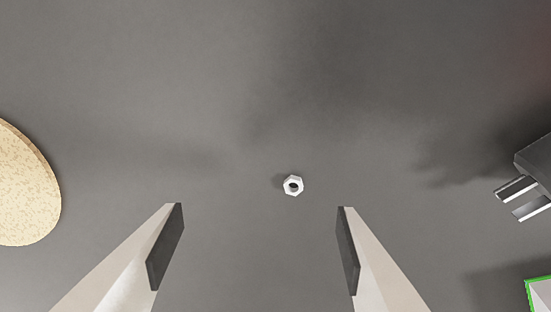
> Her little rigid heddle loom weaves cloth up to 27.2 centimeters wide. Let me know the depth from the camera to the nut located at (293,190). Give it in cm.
17.9 cm.
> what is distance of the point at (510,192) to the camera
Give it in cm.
14.2 cm.
